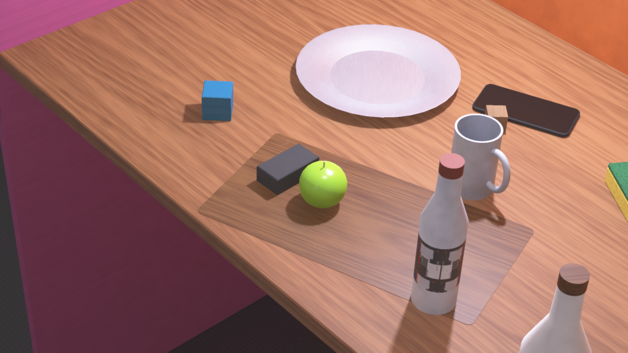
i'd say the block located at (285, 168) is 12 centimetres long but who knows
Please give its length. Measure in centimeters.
9
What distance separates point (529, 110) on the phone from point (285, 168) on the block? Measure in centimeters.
43
